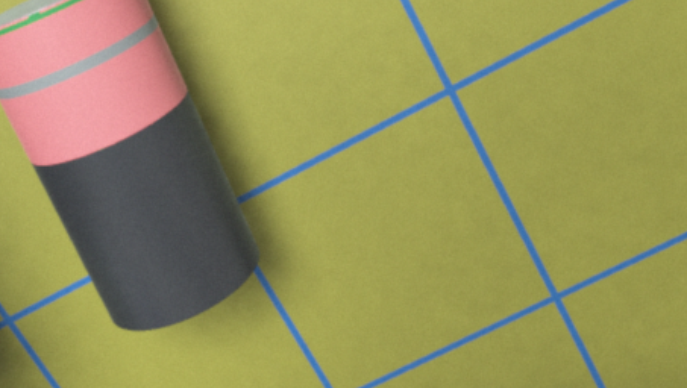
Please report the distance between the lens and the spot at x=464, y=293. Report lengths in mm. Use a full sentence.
The spot at x=464, y=293 has a depth from the camera of 173 mm.

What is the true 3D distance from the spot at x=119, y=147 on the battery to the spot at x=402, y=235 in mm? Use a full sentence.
Taking depth into account, the spot at x=119, y=147 on the battery and the spot at x=402, y=235 are 57 mm apart.

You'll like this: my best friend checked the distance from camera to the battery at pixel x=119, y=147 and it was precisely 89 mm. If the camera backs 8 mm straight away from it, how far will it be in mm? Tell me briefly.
Going by the figure you gave, it's 97 mm.

